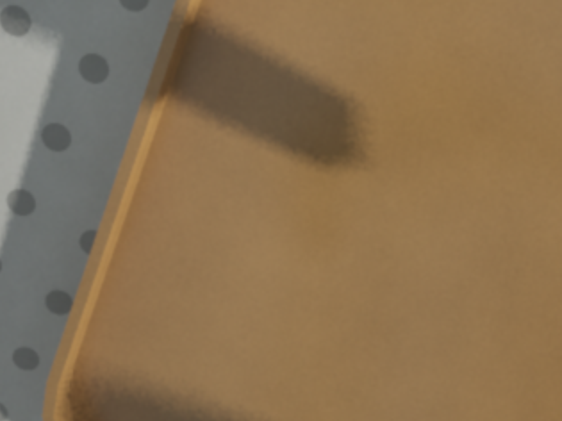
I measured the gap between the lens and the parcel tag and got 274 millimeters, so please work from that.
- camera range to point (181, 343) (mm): 163
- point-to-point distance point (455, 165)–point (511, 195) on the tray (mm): 14
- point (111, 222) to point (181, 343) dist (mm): 35
